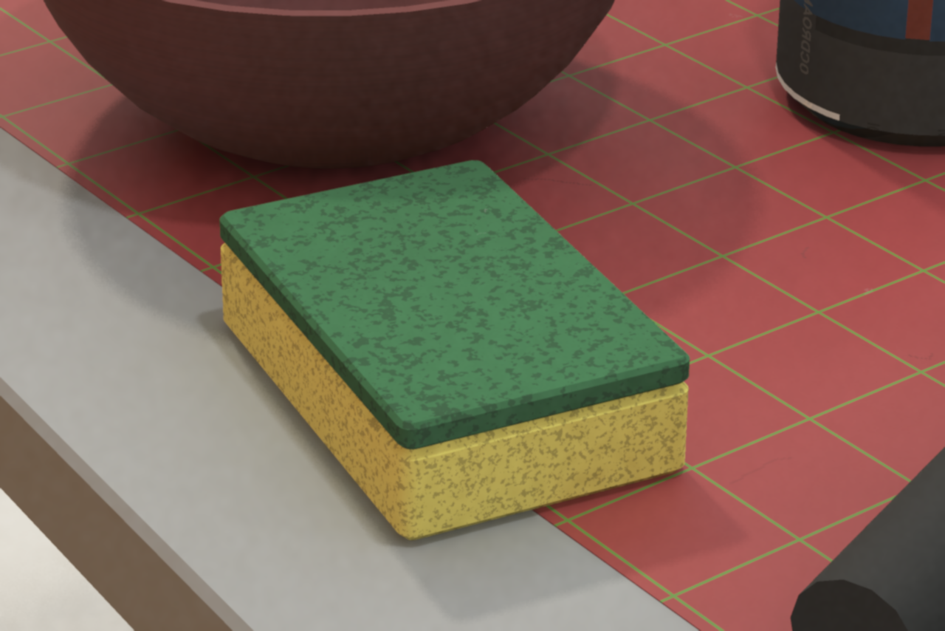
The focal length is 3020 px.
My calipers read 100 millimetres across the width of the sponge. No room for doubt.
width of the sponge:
100 millimetres.
